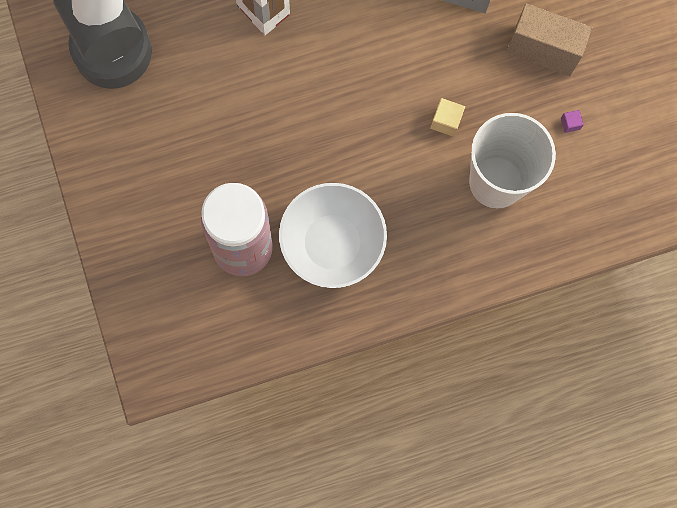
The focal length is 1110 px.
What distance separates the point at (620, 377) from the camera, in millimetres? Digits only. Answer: 1747
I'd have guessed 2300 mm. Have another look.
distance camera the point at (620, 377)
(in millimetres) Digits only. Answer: 1747
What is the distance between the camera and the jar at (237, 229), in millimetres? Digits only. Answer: 1000
